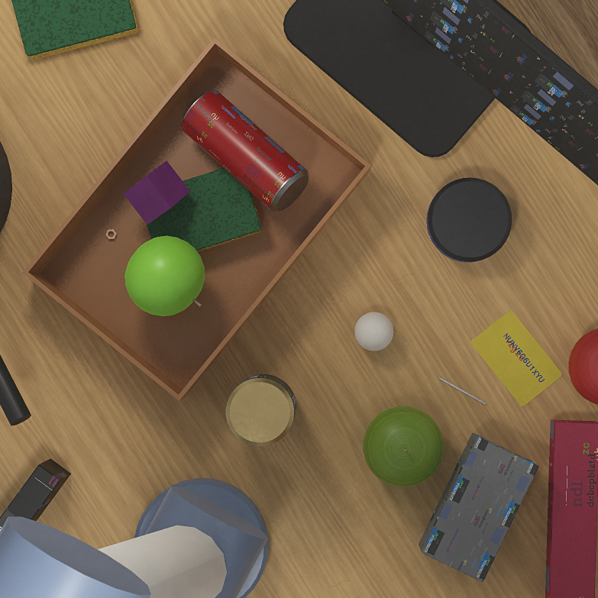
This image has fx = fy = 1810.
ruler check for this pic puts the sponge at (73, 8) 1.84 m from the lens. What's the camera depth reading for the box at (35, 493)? roughly 1.79 m
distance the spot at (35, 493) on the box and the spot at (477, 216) roughly 0.52 m
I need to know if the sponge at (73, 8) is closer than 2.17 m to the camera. yep
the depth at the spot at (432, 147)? roughly 1.86 m
